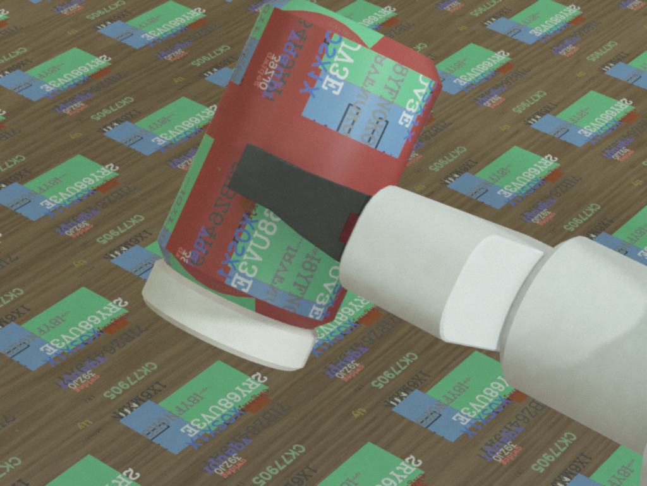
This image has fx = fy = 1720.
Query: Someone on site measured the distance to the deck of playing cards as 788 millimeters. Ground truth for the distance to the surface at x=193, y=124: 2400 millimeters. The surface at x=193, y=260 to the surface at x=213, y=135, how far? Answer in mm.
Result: 48 millimeters.
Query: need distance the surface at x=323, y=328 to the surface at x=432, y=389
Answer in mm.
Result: 162 millimeters.
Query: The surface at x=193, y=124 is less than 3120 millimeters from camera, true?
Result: Yes.
